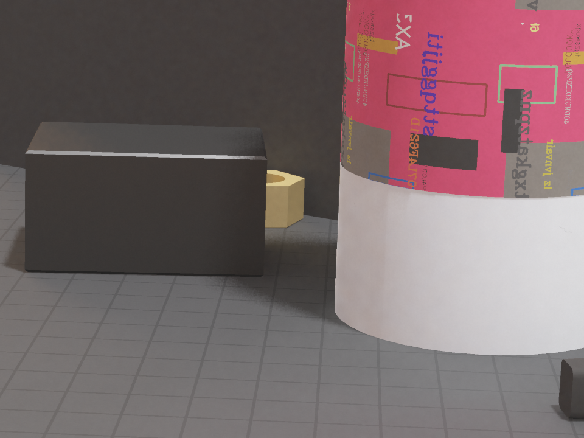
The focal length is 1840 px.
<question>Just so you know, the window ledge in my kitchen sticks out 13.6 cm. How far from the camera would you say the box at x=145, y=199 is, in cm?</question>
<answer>51.5</answer>
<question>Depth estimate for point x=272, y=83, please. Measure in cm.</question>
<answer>60.2</answer>
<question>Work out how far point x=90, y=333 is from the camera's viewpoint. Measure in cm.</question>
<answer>46.1</answer>
